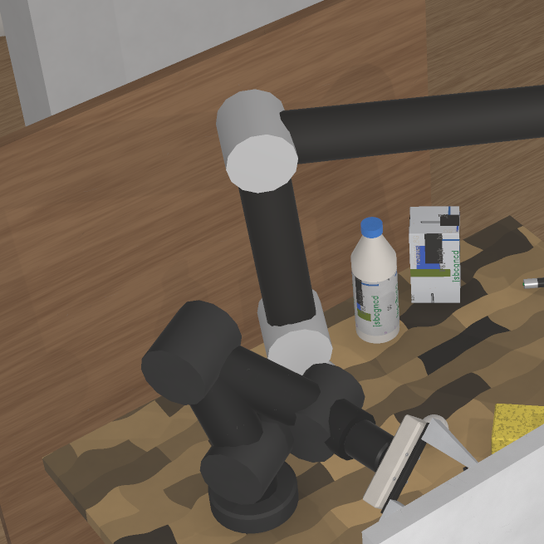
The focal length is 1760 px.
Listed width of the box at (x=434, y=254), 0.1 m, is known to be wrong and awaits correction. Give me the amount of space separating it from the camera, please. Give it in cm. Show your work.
Actual size ≈ 7.1 cm
Opposite edges: (409, 254), (459, 254)
Size in pixels = 459 - 409 = 50 px
Depth = focal length * actual size / size in pixels = 1760 * 7.1 / 50 = 249.9 cm
